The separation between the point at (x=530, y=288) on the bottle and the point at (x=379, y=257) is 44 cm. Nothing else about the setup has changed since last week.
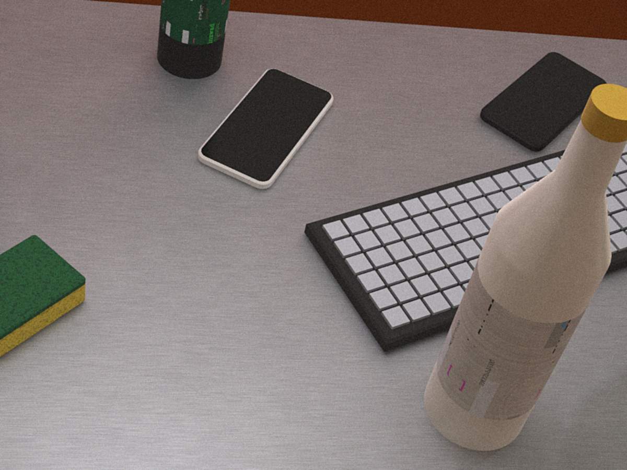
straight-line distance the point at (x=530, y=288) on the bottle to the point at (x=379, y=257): 44 cm.
